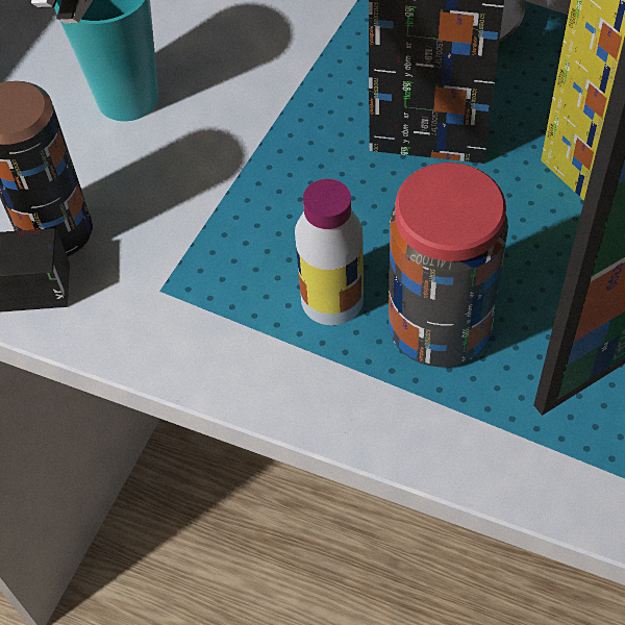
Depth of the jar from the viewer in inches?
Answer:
I'd say 27.3 in.
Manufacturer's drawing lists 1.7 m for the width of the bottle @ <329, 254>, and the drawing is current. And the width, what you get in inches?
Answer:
I think there's been a mix-up: it looks like 1.7 in, not 1.7 m.
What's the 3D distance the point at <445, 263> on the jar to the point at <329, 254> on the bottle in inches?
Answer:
Roughly 3.5 in.
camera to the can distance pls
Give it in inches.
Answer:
The camera is 29.5 in from the can.
